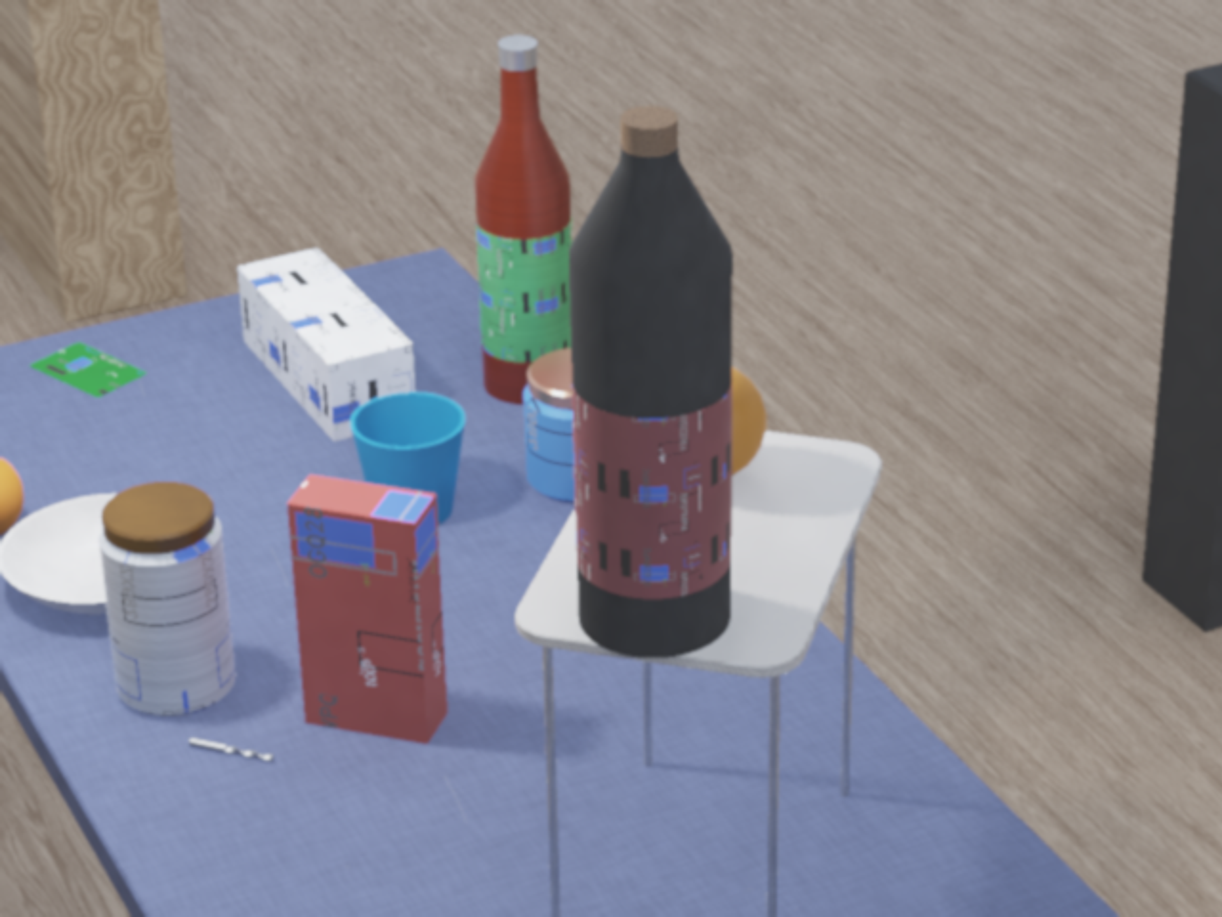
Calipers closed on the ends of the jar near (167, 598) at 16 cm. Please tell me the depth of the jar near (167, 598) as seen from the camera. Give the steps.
Actual size = 16.0 cm, as given
Opposite edges: (154, 482), (178, 715)
Apparent size = sqrt((178 - 154)**2 + (715 - 482)**2) = 234 px
Focal length ~ 3030 px
Depth = focal length * actual size / apparent size = 3030 * 16.0 / 234 = 207.2 cm
